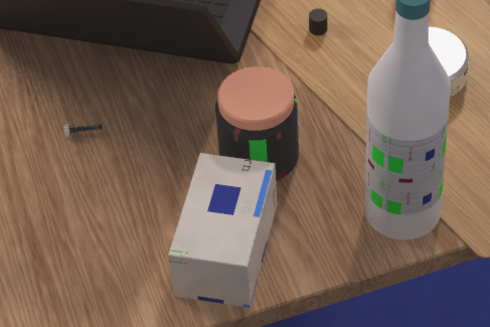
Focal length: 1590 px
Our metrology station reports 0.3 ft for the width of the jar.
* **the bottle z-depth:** 5.4 ft
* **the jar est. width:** 0.3 ft
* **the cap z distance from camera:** 6.6 ft
